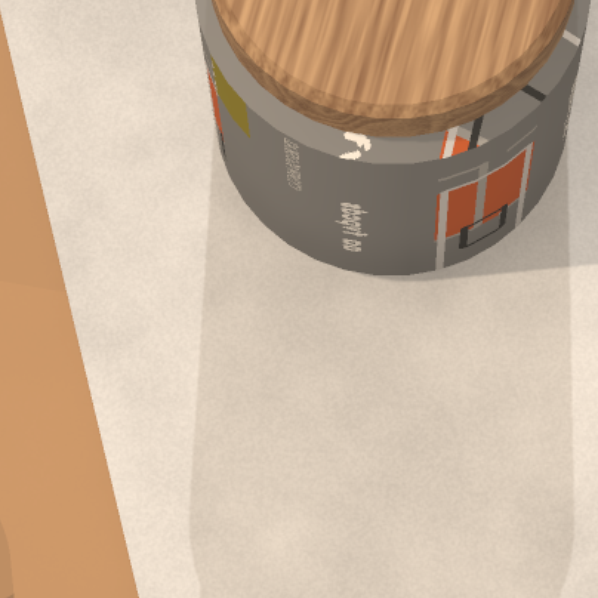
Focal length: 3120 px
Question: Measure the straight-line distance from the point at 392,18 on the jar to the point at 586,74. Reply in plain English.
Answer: Roughly 116 mm in a straight line.

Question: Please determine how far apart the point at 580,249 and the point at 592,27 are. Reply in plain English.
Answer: roughly 51 mm

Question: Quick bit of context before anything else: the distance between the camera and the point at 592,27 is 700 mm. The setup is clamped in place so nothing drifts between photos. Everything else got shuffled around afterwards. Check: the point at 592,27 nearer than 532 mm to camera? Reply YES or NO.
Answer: NO

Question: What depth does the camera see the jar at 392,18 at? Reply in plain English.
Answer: The depth is 588 mm.

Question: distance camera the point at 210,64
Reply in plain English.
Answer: The depth is 618 mm.

